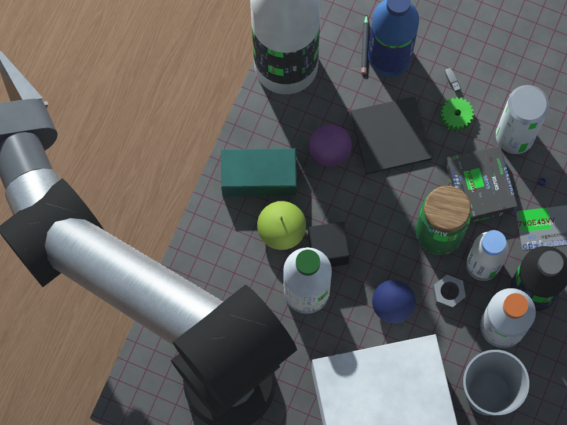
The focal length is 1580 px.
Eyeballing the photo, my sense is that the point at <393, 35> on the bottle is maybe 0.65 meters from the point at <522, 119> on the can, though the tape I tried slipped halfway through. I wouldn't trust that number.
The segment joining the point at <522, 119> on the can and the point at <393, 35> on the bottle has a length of 0.2 meters.
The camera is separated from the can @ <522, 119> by 2.01 meters.
